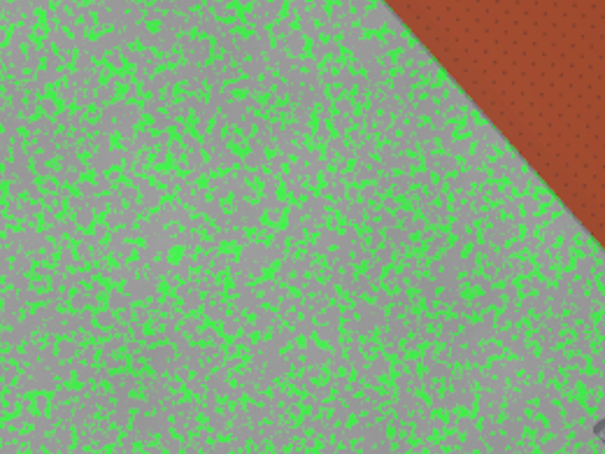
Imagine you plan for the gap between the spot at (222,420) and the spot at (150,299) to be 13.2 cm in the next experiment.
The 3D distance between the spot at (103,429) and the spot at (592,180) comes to 101.5 cm.
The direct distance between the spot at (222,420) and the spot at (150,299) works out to 5.3 cm.
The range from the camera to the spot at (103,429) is 26.2 cm.
